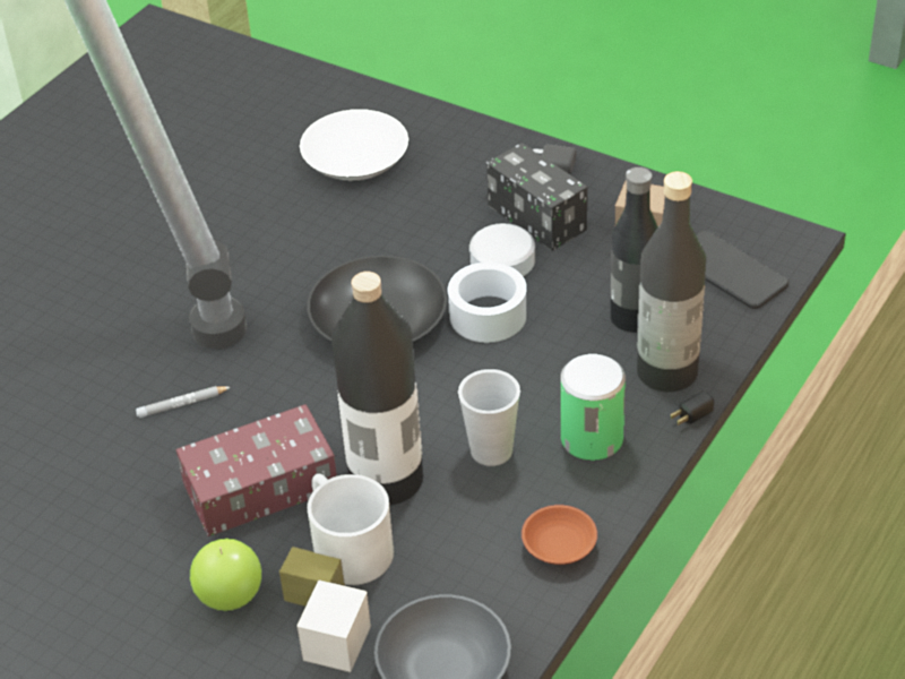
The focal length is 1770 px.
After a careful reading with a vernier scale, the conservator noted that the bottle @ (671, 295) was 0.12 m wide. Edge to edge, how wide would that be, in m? 0.12 m.
